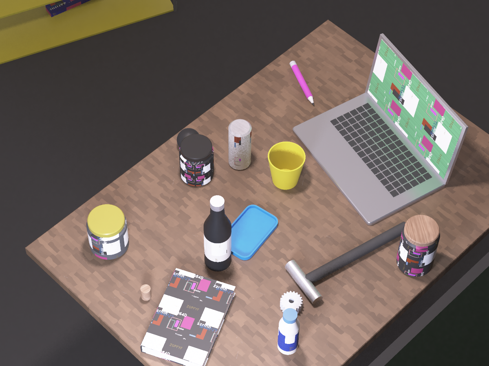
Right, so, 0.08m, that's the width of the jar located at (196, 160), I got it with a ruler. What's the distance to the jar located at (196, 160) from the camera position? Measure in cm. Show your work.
True size = 8.0 cm (your figure)
Edge pixels: (179, 160), (213, 160)
Apparent size = 213 - 179 = 34 px
Focal length ~ 1240 px
Depth = focal length * true size / apparent size = 1240 * 8.0 / 34 = 291.8 cm
